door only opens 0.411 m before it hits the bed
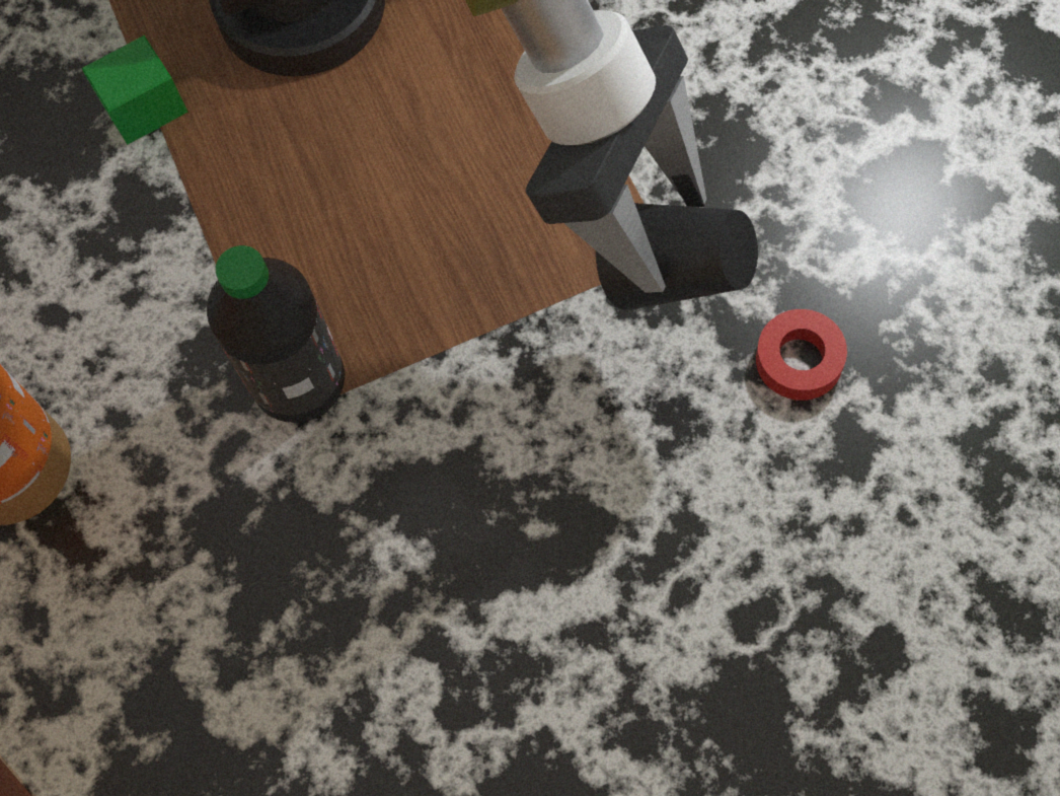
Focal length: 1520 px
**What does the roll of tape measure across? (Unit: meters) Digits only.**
0.06

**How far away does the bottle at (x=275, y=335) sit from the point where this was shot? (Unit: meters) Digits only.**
0.959

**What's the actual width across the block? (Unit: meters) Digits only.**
0.053

